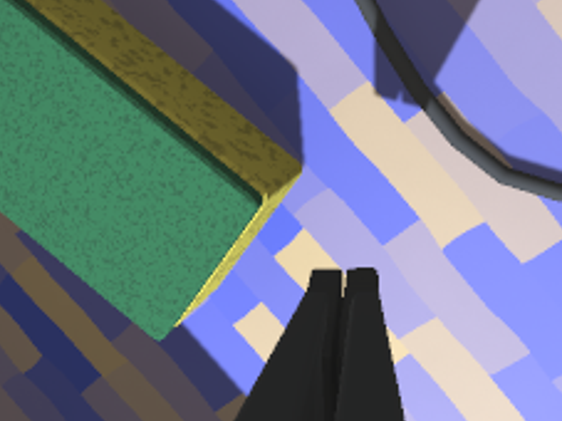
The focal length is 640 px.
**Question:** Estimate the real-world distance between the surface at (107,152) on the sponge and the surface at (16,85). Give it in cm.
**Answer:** Close to 3.2 centimetres.

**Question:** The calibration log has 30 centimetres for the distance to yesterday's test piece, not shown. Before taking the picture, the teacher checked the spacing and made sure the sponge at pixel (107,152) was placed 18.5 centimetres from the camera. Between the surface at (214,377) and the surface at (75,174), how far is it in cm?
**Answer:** 9.8 centimetres

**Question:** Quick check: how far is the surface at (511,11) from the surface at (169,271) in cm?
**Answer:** 12 centimetres

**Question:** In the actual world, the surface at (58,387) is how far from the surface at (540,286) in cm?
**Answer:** Straight line: 20.1 centimetres.

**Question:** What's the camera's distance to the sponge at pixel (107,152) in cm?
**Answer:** 18.5 centimetres, going by the figure you gave.

